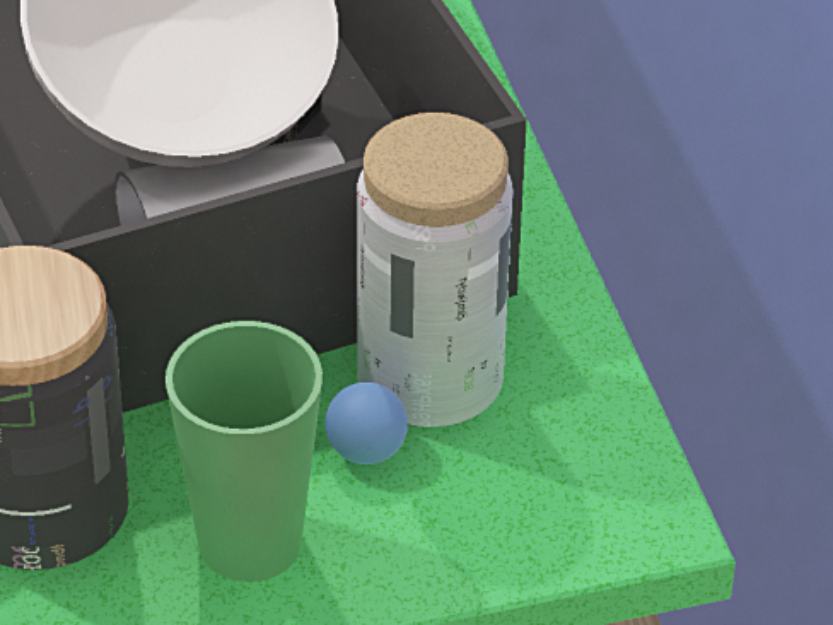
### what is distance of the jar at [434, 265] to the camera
1.35 metres.

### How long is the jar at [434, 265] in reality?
0.16 metres.

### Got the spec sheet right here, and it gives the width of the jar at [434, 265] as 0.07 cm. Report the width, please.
It looks closer to 0.07 metres, so I'd double-check that 0.07 cm.

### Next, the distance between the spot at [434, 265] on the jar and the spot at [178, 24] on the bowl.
0.26 metres.

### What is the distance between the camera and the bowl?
1.53 metres.

